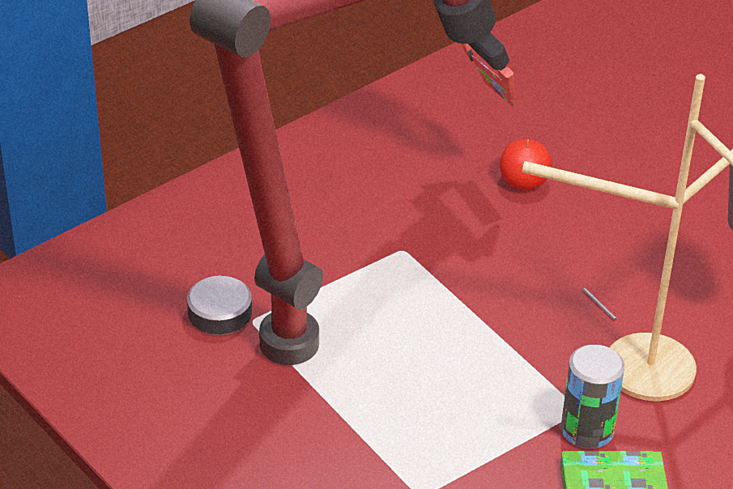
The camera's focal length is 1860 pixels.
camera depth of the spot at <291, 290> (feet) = 7.6
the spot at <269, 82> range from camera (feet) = 13.8
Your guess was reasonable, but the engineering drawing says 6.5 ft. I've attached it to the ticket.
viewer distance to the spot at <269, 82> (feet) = 6.5
